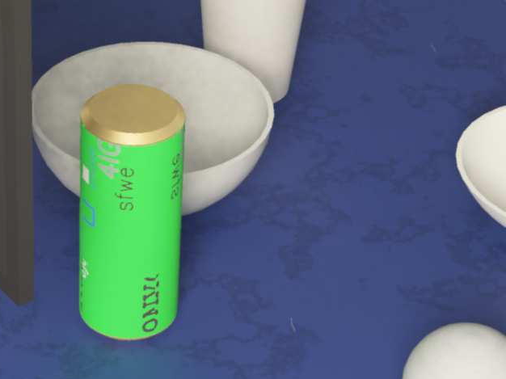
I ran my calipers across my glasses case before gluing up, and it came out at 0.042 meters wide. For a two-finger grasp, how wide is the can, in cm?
5.2 centimetres
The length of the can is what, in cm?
13.9 centimetres
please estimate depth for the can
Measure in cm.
105.1 centimetres
